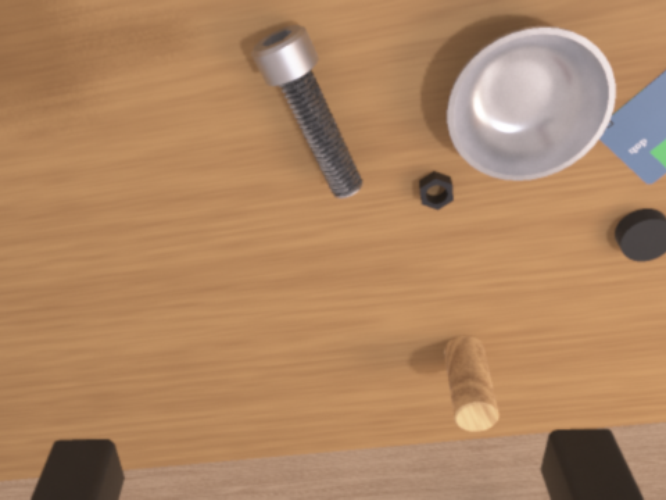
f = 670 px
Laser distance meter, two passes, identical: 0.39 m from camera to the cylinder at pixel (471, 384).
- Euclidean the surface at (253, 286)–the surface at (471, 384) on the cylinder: 0.141 m
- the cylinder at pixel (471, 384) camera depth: 0.39 m
